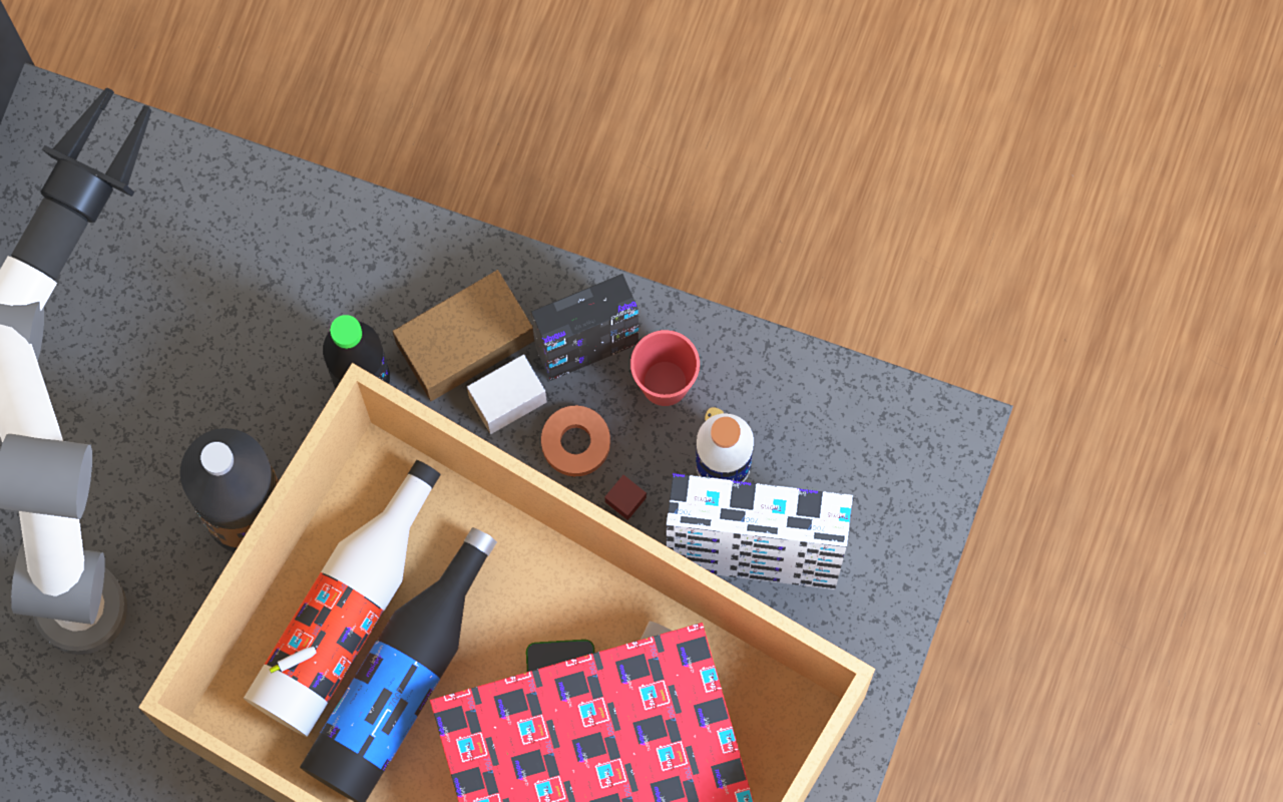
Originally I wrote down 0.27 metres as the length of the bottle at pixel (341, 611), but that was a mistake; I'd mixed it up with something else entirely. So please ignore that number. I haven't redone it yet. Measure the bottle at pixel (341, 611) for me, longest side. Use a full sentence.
The true length of the bottle at pixel (341, 611), not its pixel size, is 0.31 metres.
